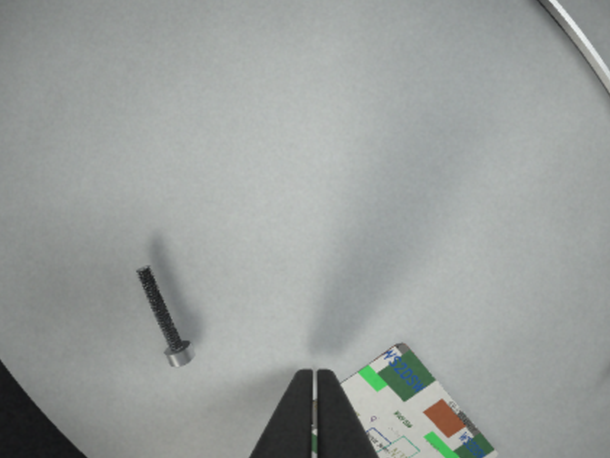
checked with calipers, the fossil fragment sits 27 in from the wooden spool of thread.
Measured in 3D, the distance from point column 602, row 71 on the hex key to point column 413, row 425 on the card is 5.8 in.
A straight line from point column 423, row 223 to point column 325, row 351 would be 2 in long.
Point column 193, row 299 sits 4.1 in from the camera.
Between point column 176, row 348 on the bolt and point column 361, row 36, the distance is 4.3 in.
